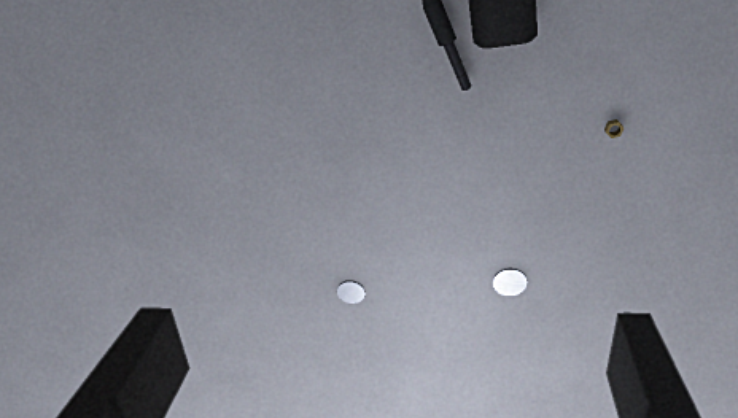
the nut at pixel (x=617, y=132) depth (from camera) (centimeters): 35
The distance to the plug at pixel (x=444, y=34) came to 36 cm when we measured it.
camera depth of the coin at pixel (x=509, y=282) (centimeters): 46
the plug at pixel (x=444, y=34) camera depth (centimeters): 36
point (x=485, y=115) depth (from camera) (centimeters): 40
